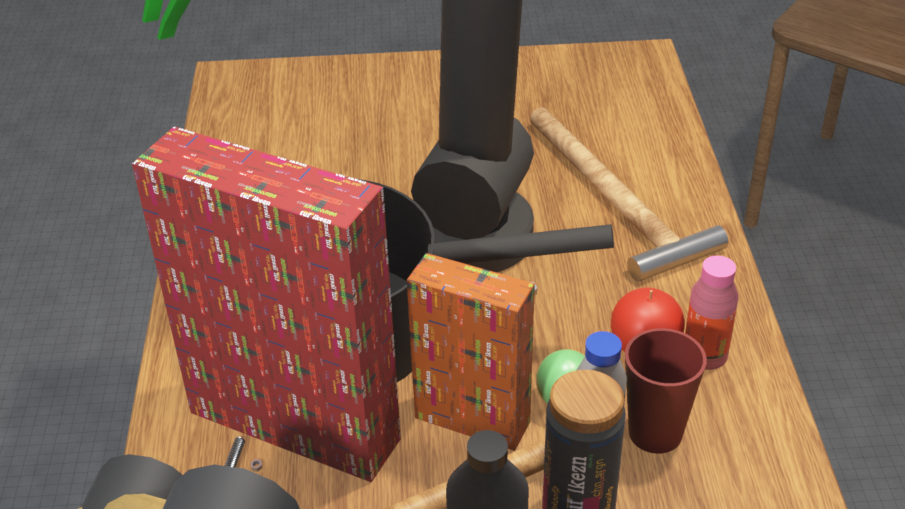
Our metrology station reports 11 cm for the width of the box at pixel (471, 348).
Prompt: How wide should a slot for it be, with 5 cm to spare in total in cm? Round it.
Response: 16 cm.

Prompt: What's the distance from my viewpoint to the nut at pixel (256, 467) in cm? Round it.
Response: 112 cm.

